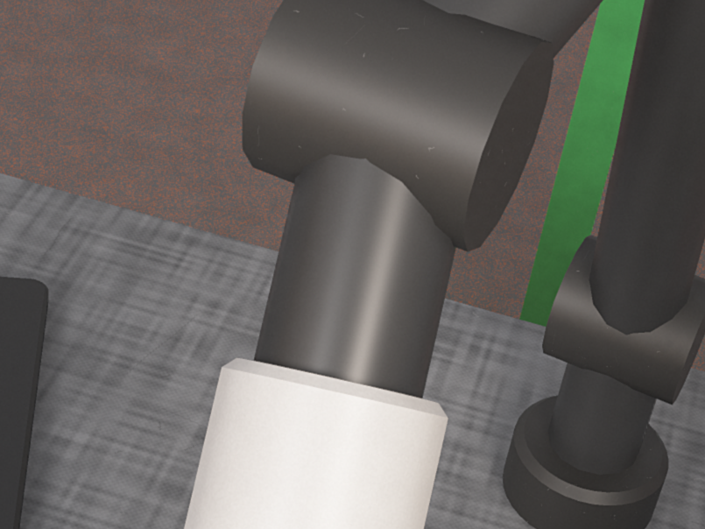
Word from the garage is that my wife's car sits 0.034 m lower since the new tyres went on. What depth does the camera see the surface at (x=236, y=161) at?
The surface at (x=236, y=161) sits about 2.595 m away.
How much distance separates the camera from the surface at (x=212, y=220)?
Somewhere near 2.47 m.
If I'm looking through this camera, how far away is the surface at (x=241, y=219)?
Around 2.481 m.
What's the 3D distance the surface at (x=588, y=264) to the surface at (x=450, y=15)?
Just about 0.317 m.
